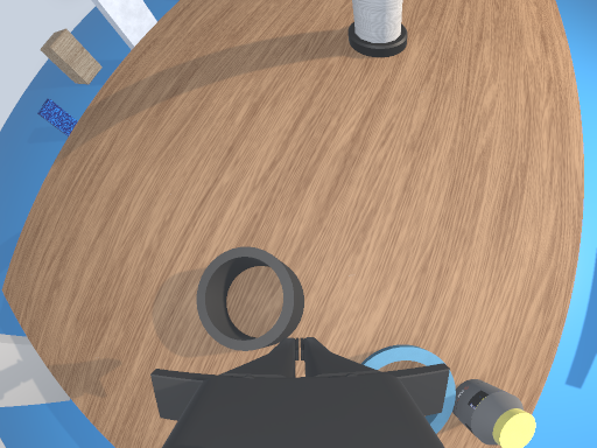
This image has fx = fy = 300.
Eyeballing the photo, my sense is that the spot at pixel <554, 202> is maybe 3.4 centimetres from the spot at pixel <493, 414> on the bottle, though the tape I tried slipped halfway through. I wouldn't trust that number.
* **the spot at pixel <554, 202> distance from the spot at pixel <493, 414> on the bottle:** 25.5 centimetres
